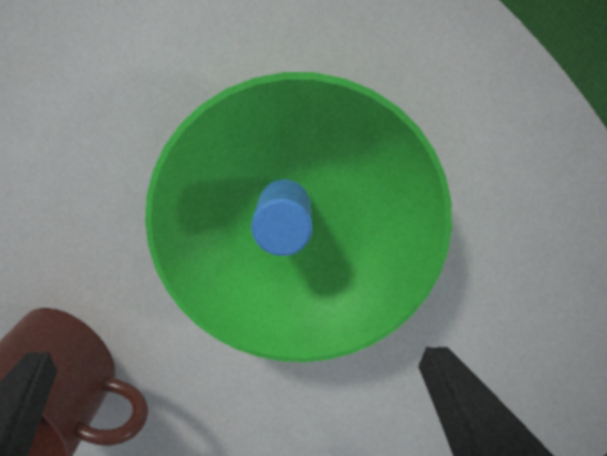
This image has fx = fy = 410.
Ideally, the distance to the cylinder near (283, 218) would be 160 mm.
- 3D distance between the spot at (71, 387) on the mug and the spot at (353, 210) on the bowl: 185 mm
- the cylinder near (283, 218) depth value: 167 mm
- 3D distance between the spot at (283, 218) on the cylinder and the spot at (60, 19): 158 mm
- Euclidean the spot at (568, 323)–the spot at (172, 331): 262 mm
